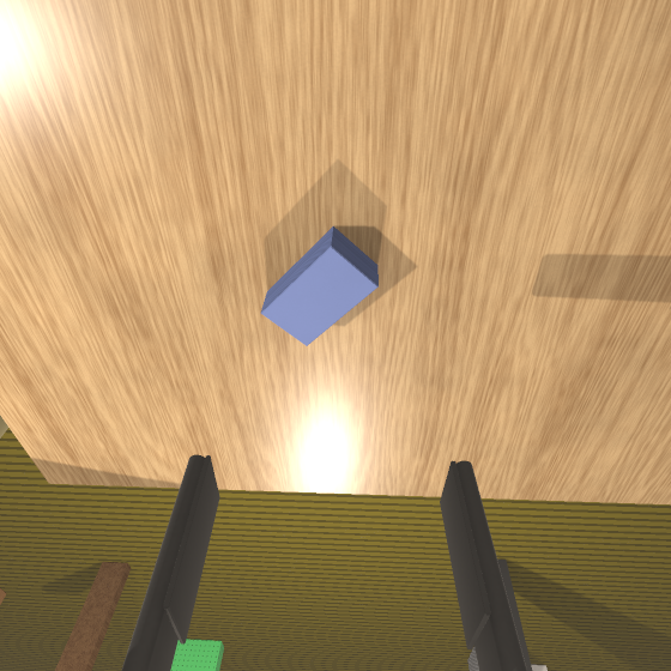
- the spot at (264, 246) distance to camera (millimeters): 207
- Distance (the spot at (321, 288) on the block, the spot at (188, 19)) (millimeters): 105
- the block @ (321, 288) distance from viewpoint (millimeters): 197
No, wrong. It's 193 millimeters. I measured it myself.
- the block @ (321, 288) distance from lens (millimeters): 193
